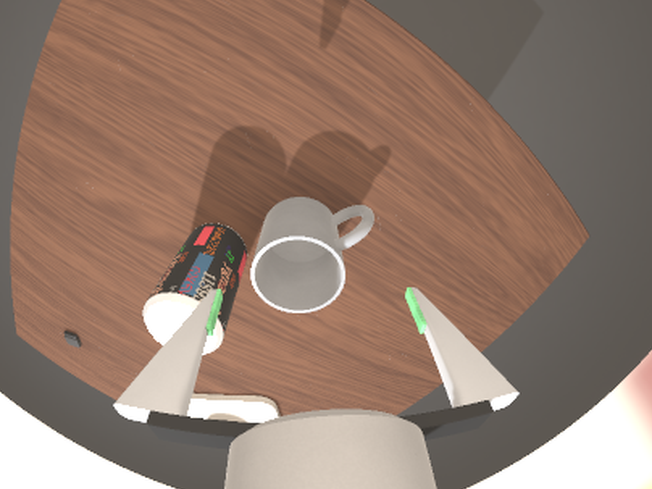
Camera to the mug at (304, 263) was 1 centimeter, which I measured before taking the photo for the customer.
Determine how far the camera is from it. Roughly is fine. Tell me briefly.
About 32 centimeters, going by the photo. Is 1 centimeter a typo?
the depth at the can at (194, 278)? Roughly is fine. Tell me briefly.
Around 22 centimeters.
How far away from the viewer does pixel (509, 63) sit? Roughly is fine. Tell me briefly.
Maybe 87 centimeters.
